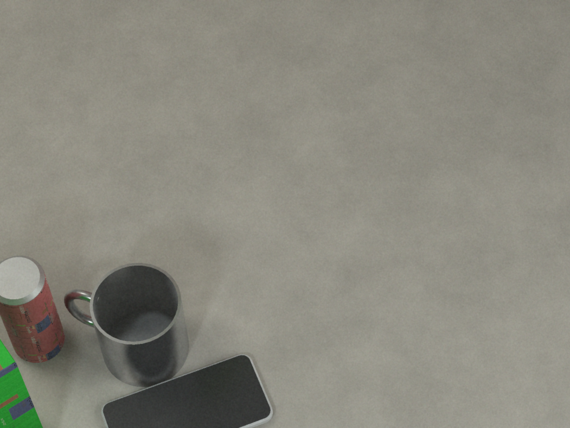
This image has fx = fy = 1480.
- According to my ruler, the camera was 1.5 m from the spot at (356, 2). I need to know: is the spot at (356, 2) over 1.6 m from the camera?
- no
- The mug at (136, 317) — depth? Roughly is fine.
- It's 1.3 m away.
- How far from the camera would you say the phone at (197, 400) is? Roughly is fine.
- 1.3 m.
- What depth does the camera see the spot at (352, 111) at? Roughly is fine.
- 1.4 m.
